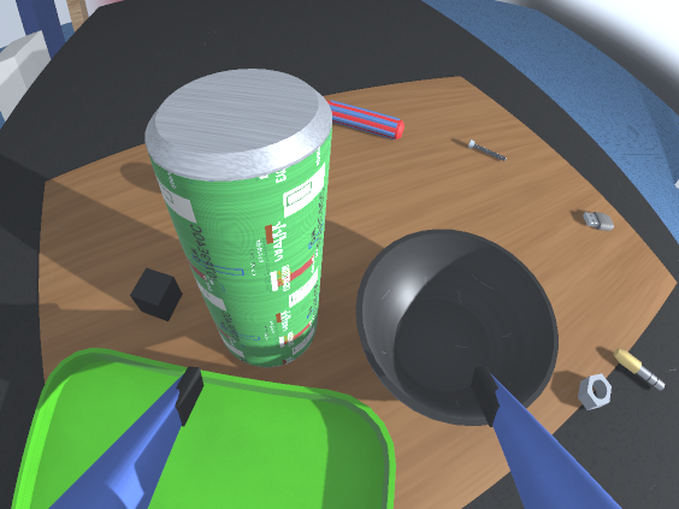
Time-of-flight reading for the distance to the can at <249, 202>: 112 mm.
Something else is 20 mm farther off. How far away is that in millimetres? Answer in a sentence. It works out to 132 mm.
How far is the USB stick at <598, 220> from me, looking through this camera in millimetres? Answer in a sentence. The depth is 342 mm.
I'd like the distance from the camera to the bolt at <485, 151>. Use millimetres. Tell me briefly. 395 mm from the camera.
